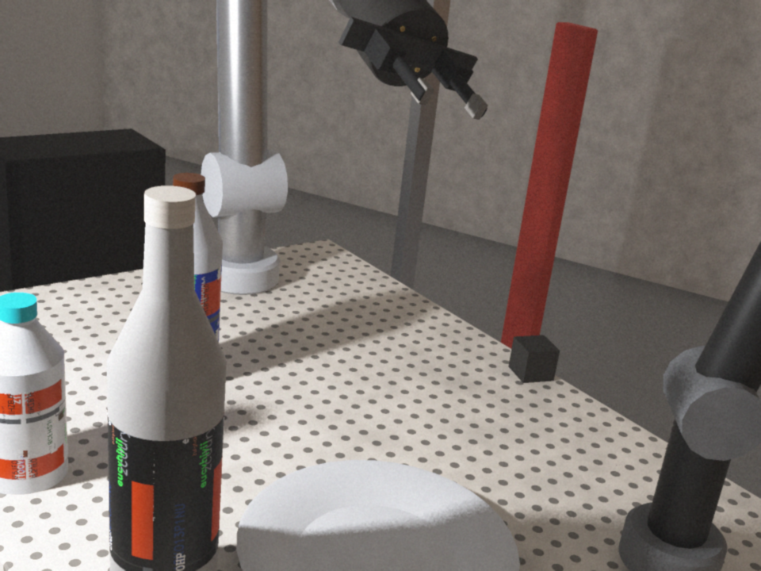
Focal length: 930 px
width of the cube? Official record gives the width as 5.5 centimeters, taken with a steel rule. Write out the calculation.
Real size ≈ 5.5 cm (as stated)
No estimate is needed, so the answer is 5.5 cm.
